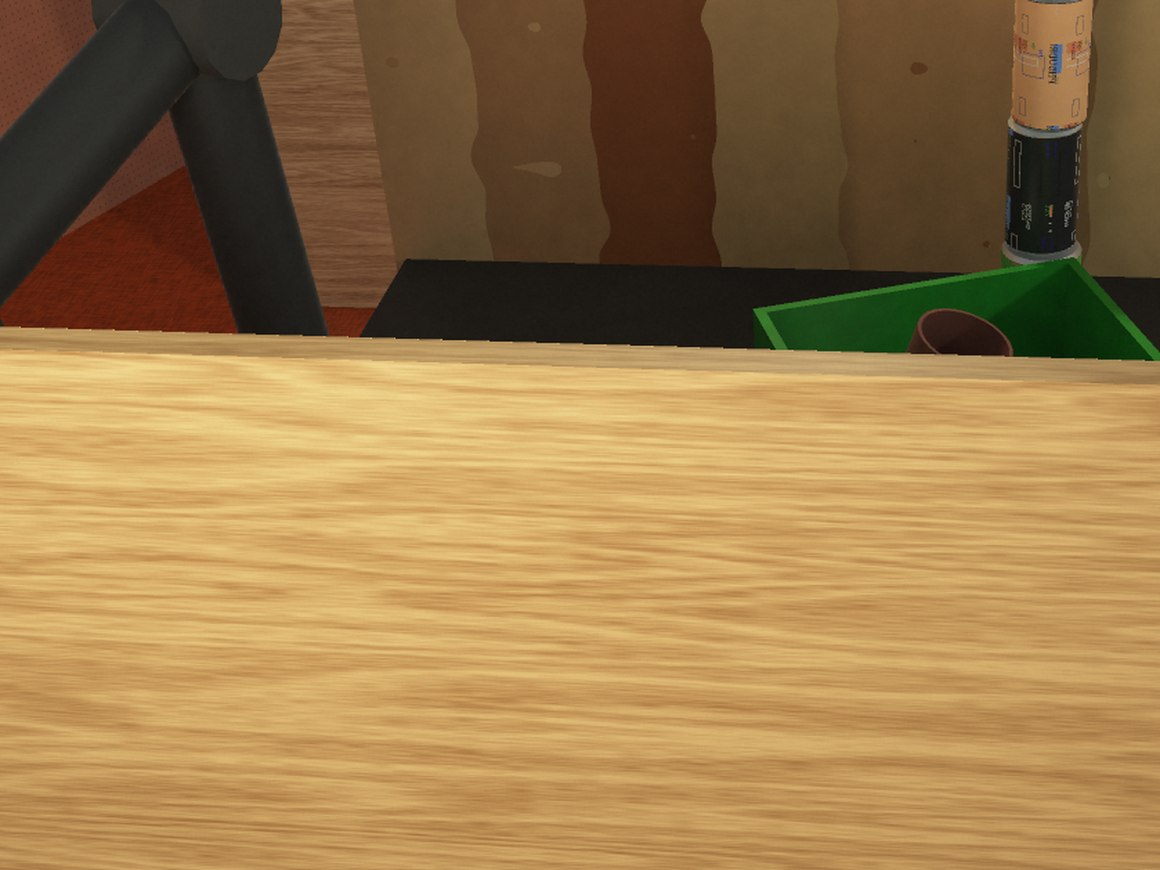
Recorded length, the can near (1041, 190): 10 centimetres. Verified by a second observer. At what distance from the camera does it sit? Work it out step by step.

Real size = 10.0 cm (from the question)
Opposite edges: (1038, 256), (1044, 133)
Apparent size = sqrt((1044 - 1038)^2 + (256 - 133)^2) = 123 px
Focal length: about 2000 px
Depth = focal length * real size / apparent size = 2000 * 10.0 / 123 = 162.6 cm
